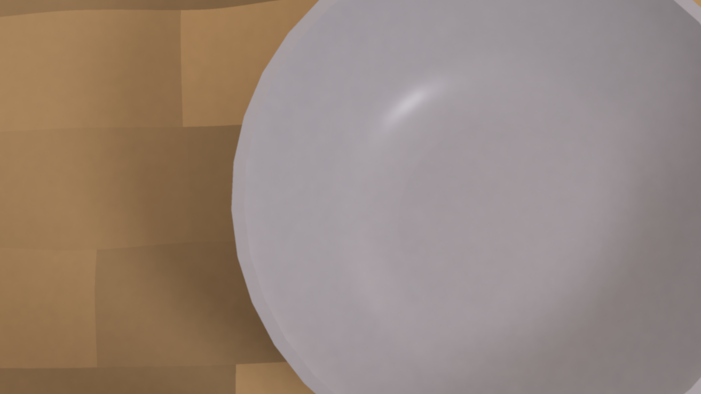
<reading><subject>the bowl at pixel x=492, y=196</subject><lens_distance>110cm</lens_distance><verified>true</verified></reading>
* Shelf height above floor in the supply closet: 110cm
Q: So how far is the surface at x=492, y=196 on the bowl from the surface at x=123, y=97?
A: 13.4cm
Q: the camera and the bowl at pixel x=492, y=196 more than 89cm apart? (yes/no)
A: yes
